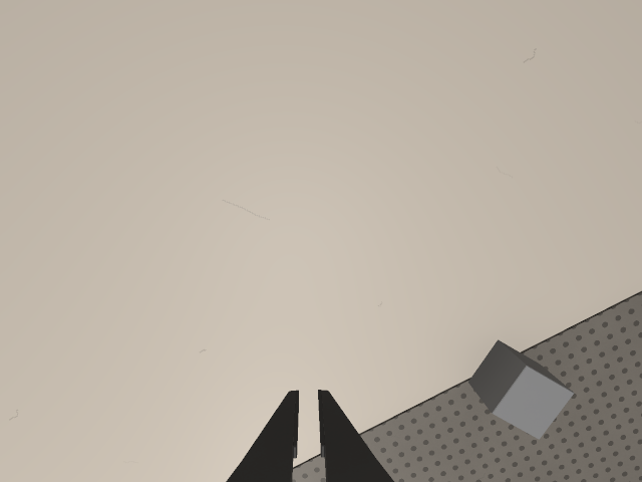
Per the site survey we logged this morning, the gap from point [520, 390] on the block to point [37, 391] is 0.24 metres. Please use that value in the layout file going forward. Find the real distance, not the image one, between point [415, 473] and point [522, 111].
0.197 metres
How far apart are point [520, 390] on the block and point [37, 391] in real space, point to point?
0.24 metres
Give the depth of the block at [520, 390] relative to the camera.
0.177 metres
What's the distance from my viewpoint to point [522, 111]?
0.183 metres
